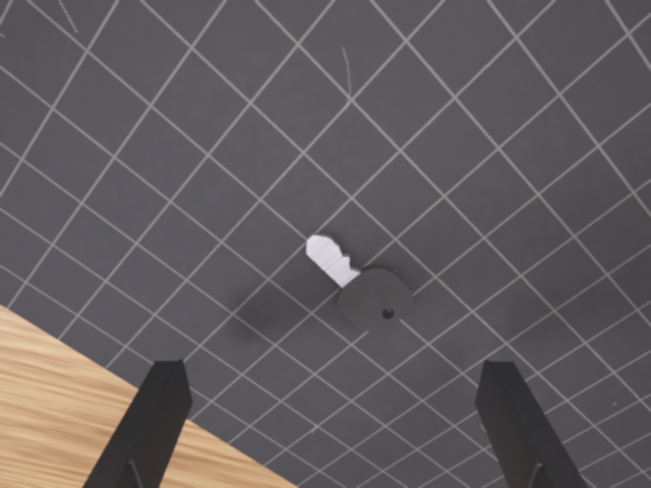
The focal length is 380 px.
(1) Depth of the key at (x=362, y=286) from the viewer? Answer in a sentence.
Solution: I'd estimate 11.5 centimetres.
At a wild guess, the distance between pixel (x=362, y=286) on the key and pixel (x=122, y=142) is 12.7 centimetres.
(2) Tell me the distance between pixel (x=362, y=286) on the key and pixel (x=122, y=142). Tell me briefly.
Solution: About 7.8 centimetres, straight-line.
